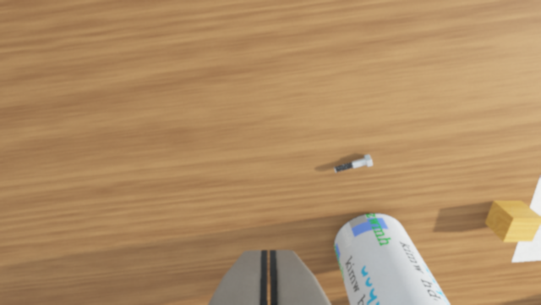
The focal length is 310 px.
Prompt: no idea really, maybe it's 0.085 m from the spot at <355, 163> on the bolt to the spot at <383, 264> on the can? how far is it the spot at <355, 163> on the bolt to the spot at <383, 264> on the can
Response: 0.078 m

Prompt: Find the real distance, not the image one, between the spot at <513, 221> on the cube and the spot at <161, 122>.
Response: 0.3 m

